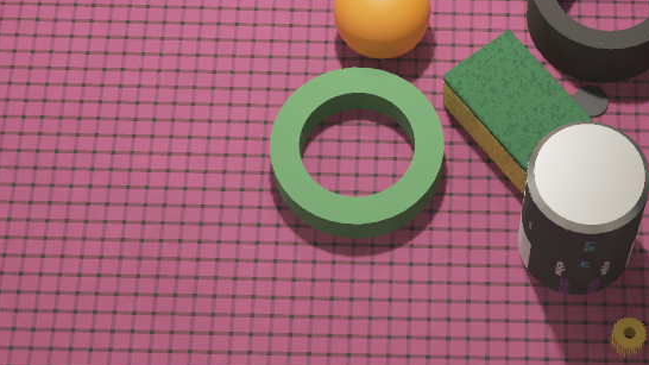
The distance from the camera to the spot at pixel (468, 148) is 113.4 cm.
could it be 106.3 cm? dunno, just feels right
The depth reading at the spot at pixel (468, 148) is 113.4 cm.
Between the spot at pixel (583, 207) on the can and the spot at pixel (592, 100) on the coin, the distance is 16.8 cm.
